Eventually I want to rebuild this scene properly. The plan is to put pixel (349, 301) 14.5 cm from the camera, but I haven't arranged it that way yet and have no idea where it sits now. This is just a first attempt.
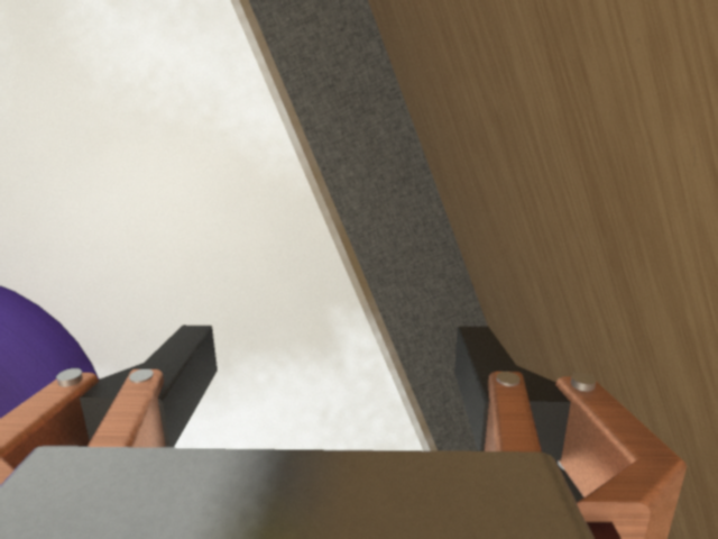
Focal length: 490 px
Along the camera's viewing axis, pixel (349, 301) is 15 cm out.
